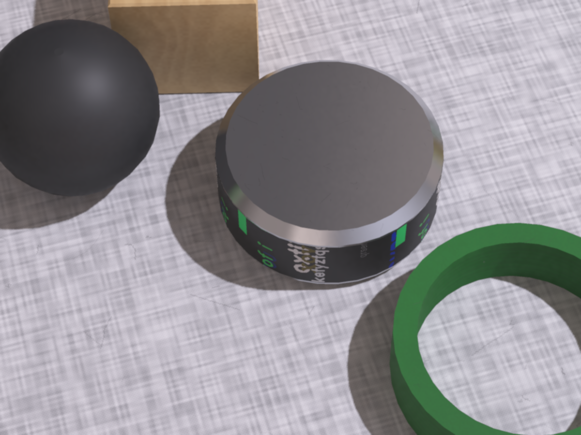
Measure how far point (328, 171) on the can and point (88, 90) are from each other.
92 mm

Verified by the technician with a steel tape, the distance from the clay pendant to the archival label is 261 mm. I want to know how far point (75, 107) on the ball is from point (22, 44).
34 mm

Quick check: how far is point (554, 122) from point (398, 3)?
87 mm

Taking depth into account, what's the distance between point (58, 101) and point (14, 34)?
108 mm

